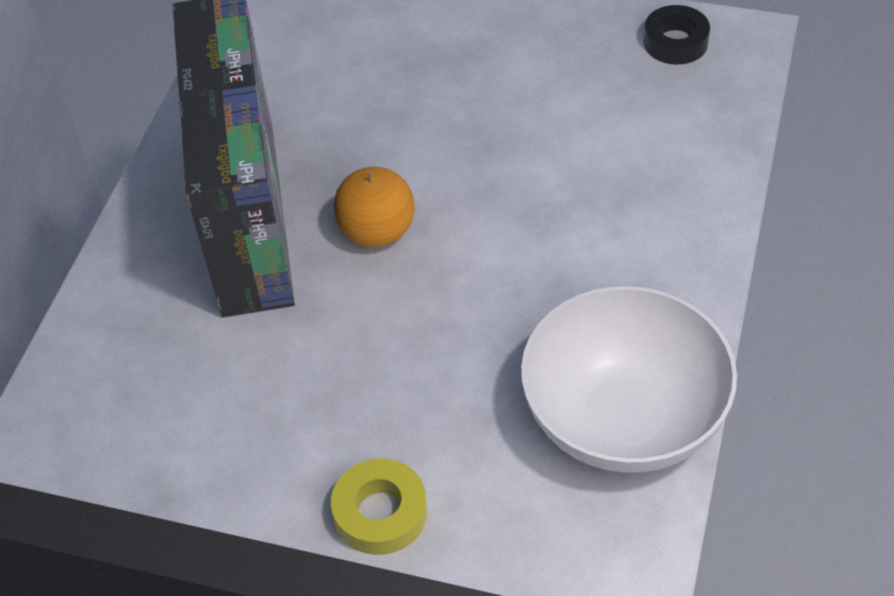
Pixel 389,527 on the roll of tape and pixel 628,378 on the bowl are 21.5 centimeters apart.
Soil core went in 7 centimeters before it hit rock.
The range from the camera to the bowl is 105.5 centimeters.
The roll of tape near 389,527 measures 6.6 centimeters across.
